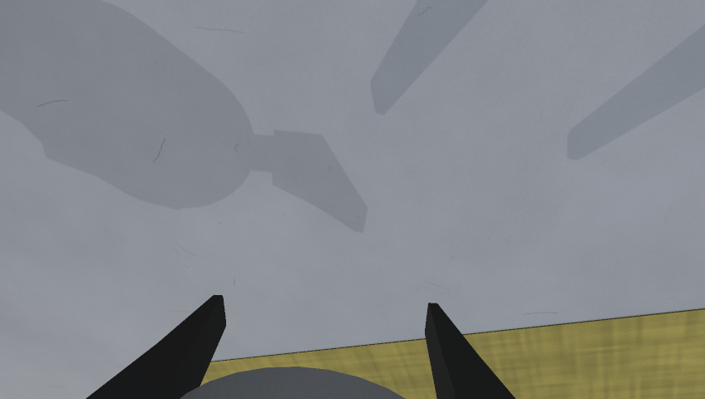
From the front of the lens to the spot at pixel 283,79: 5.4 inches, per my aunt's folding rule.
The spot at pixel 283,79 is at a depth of 5.4 inches.
